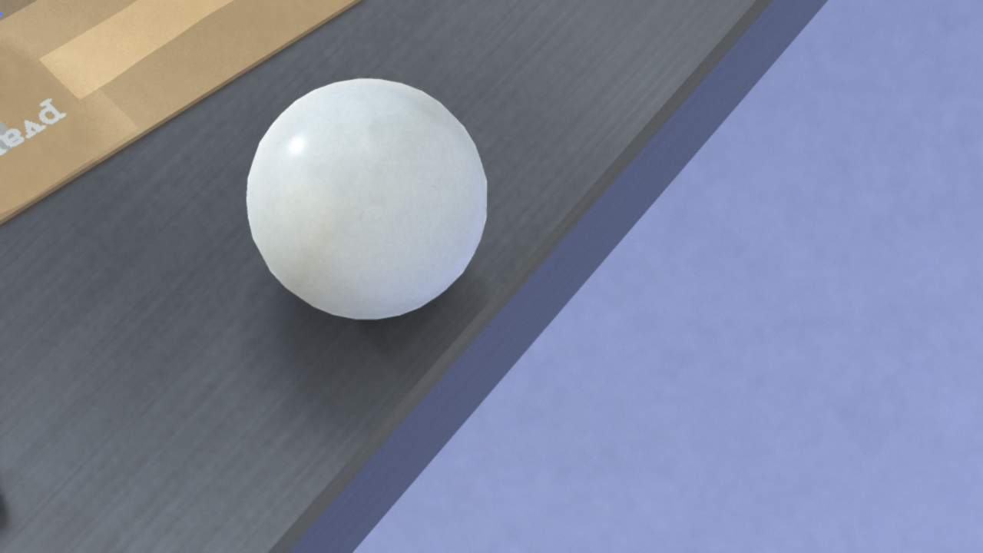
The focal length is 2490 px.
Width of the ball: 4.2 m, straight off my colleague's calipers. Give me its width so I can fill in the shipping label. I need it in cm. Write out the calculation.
4.2 m can't be right, so I'll go by the picture.
Depth ≈ 43.6 cm
Opposite edges: (246, 198), (486, 198)
Size in pixels = 486 − 246 = 240 px
True size = depth × size in pixels / focal length = 43.6 × 240 / 2490 = 4.2 cm
